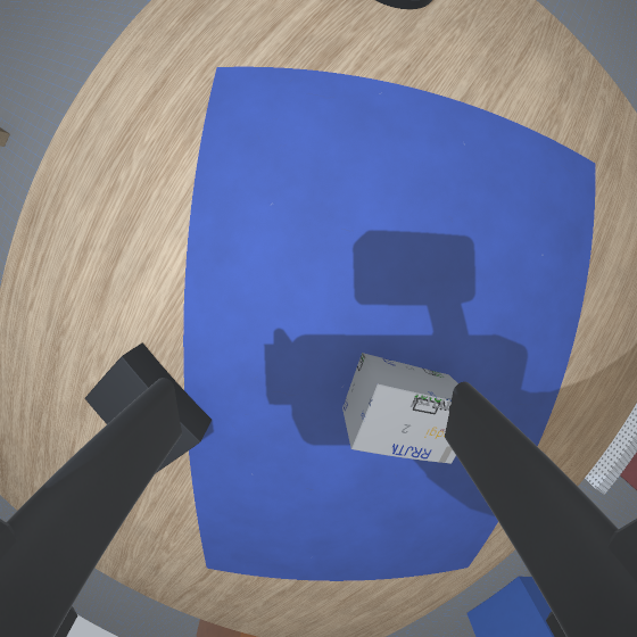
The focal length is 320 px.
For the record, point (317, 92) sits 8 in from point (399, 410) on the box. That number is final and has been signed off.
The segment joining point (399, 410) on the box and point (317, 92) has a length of 8 in.
